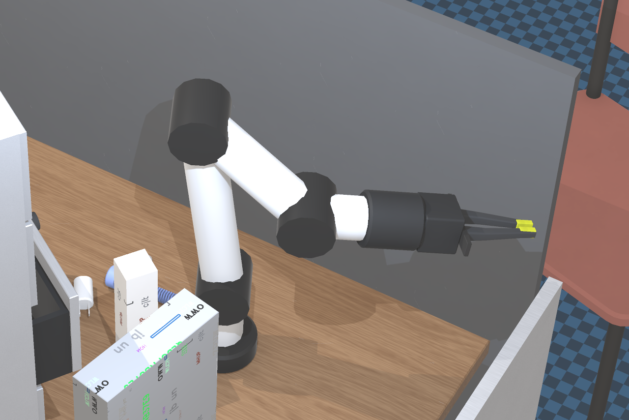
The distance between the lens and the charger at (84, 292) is 2.88 metres.
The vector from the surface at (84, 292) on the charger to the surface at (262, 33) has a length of 0.43 metres.
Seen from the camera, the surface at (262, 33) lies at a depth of 2.93 metres.
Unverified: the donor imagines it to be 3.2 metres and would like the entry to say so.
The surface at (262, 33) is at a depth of 2.93 metres.
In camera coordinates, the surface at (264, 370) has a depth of 2.84 metres.
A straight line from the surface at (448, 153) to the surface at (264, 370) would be 0.39 metres long.
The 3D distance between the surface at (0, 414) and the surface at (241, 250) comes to 0.4 metres.
